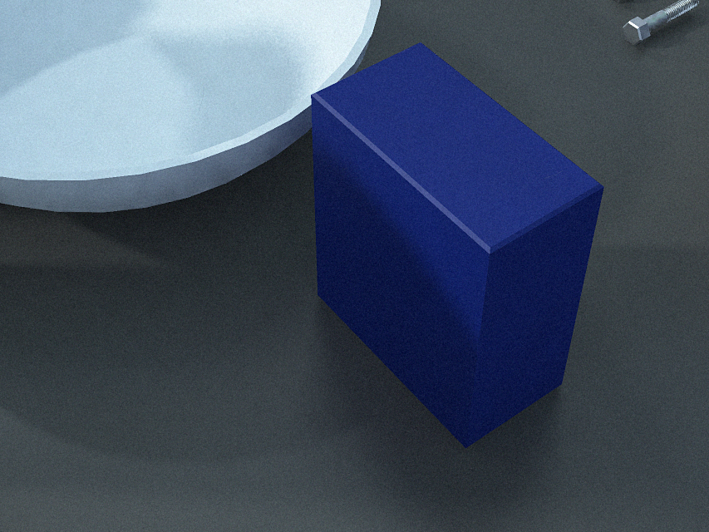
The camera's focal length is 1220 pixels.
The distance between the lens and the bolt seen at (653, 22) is 40.9 cm.
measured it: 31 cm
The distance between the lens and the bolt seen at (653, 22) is 31 cm.
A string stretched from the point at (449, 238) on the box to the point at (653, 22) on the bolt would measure 14.1 cm.
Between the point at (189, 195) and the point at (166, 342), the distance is 3.1 cm.
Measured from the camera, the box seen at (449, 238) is 19.6 cm away.
